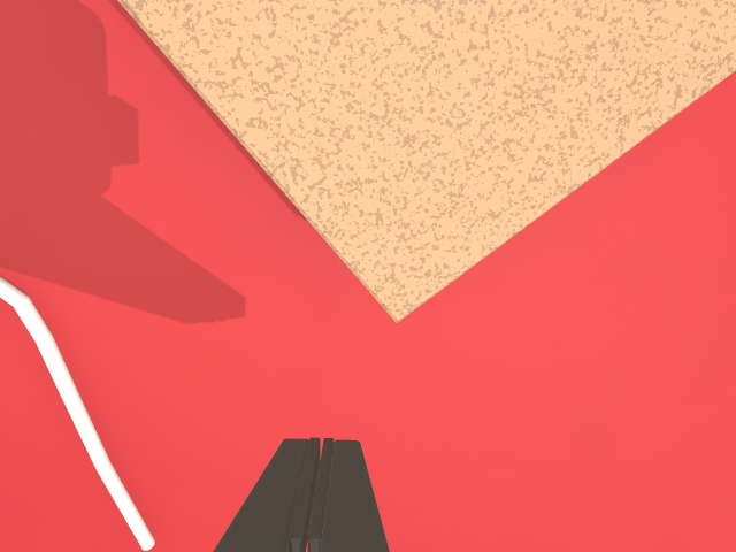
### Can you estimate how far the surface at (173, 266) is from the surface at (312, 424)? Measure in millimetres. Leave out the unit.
65

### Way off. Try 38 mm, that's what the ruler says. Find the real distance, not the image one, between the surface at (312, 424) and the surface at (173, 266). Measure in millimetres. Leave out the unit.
38

